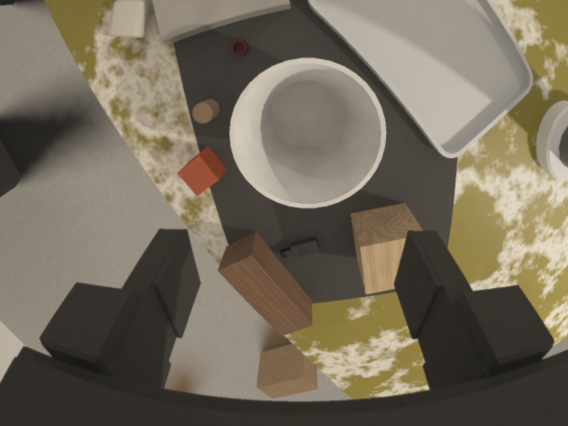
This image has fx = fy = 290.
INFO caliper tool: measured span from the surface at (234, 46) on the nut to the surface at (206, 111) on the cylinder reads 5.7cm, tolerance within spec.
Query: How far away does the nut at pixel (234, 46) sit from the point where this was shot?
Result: 20.2cm
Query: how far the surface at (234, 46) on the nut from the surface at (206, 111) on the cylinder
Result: 5.7cm
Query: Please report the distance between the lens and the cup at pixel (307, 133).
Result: 23.5cm
